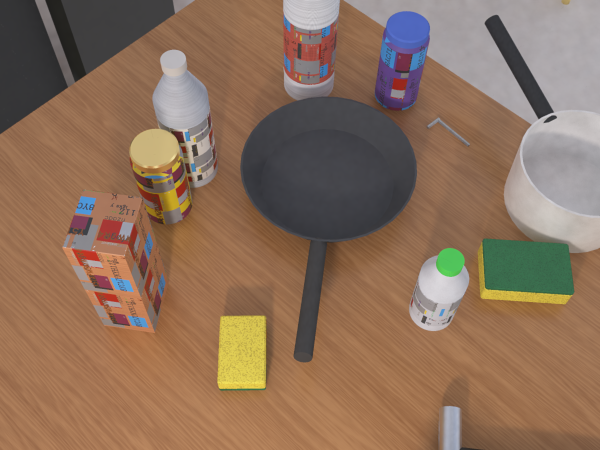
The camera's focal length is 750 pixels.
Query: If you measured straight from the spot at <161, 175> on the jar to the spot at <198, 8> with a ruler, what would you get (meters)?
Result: 0.428 meters
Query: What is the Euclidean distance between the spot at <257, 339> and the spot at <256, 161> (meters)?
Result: 0.268 meters
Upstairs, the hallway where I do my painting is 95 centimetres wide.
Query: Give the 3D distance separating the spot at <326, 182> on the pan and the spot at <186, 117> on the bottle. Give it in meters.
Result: 0.233 meters
